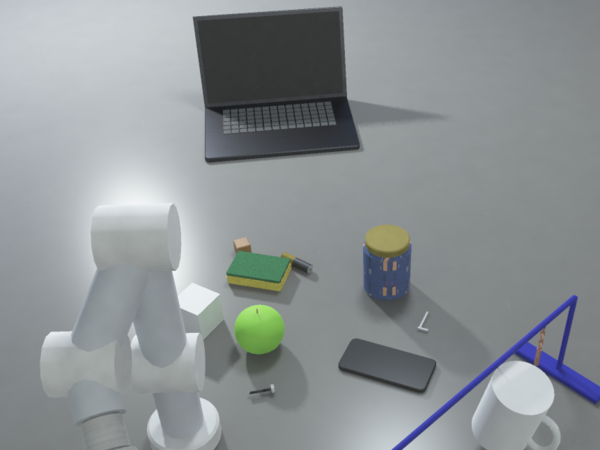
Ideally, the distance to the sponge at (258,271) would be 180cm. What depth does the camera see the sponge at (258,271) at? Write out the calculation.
Real span ≈ 10.9 cm
Edge pixels: (230, 266), (287, 275)
Span in pixels = √((287 − 230)² + (275 − 266)²) = 58 px
Focal length ≈ 790 px
Distance = focal length × real span / span in pixels = 790 × 10.9 / 58 = 148.5 cm
